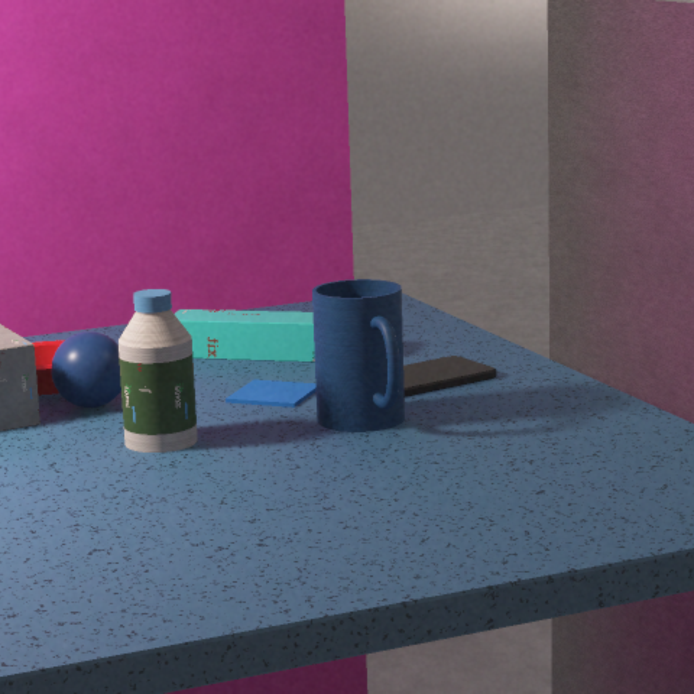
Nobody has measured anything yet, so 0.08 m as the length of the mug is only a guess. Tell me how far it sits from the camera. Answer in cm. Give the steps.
True size ~ 13.3 cm
Edge pixels: (356, 279), (361, 431)
Apparent size = sqrt((361 - 356)**2 + (431 - 279)**2) = 152 px
Focal length ~ 1800 px
Depth = focal length * true size / apparent size = 1800 * 13.3 / 152 = 157.5 cm
